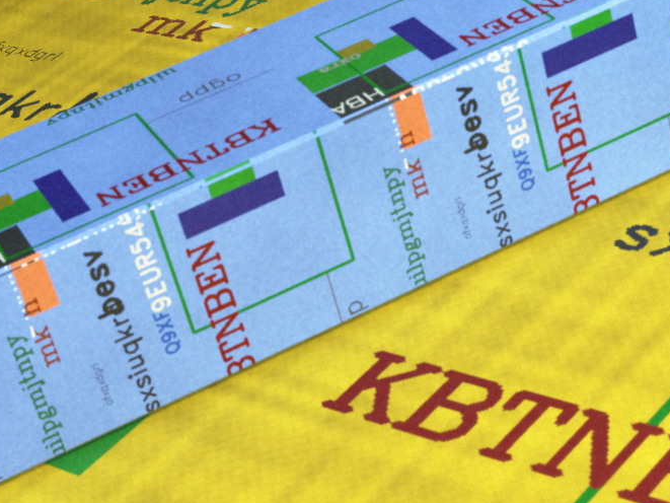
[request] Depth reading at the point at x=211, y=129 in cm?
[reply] About 34.3cm.
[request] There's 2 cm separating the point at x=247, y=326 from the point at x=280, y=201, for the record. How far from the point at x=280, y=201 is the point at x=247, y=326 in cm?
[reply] 2cm.
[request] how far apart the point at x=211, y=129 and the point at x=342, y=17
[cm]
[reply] About 3.4cm.
